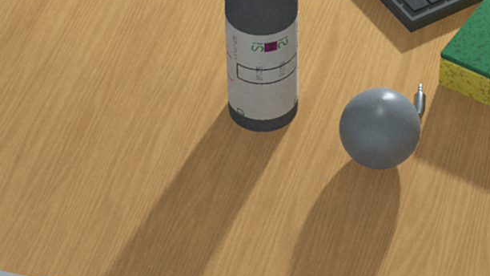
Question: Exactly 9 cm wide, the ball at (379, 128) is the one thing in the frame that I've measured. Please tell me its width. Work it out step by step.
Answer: Physical size = 9.0 cm (your figure)
No estimate is needed, so the answer is 9.0 cm.
